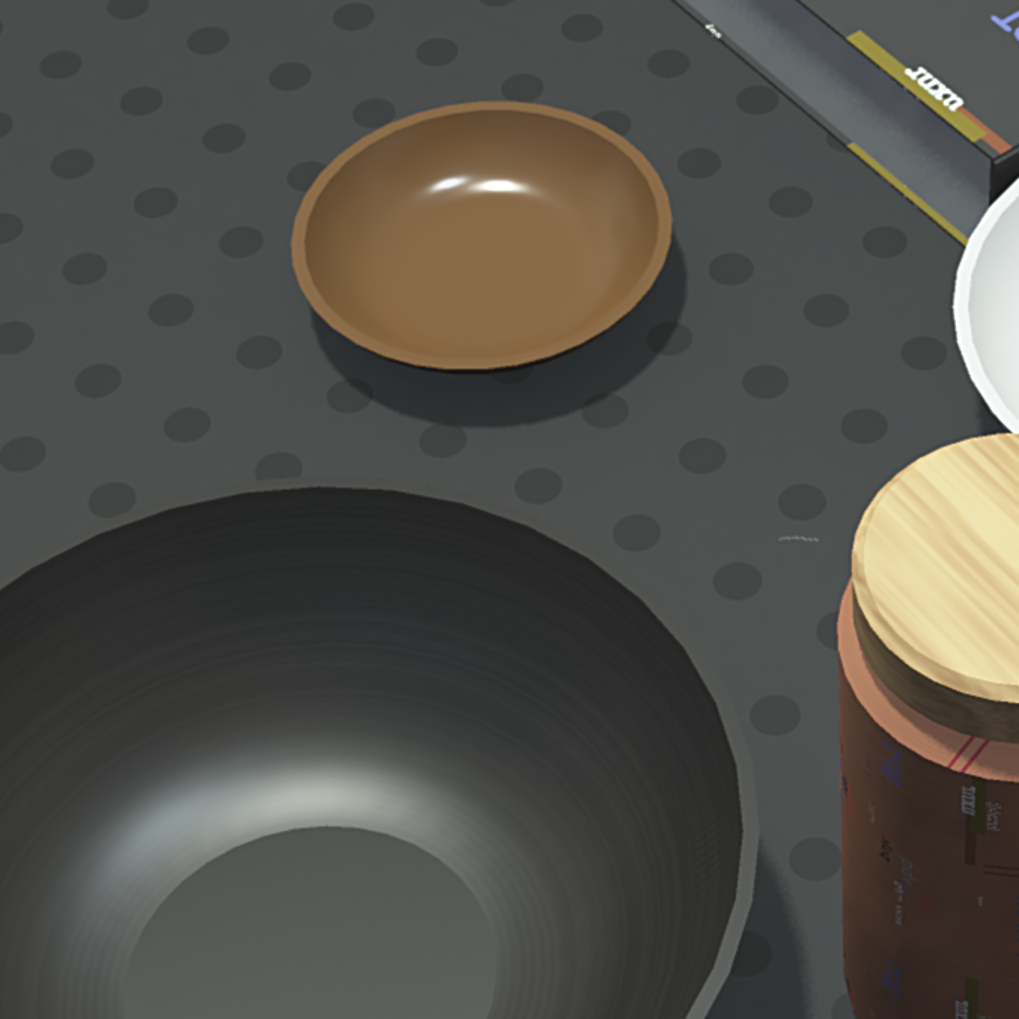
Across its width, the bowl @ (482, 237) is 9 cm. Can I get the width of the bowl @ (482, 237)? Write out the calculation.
Real size = 9.0 cm (as stated)
So the width is 9.0 cm.
